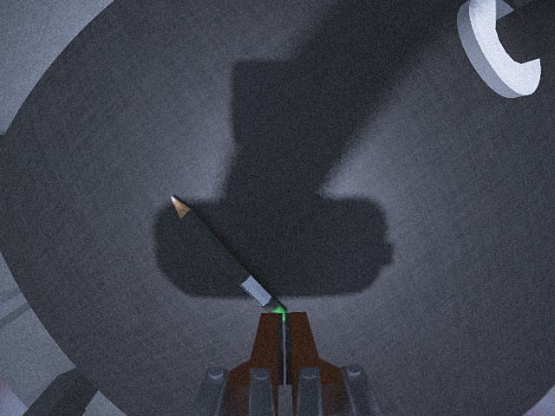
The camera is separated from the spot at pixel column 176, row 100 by 0.138 m.
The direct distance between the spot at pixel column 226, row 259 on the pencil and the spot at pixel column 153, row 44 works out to 0.149 m.
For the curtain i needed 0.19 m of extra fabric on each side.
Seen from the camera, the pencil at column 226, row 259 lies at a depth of 0.145 m.
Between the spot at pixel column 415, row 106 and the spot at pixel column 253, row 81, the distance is 0.102 m.
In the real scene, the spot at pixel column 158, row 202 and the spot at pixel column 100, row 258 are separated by 0.072 m, point to point.
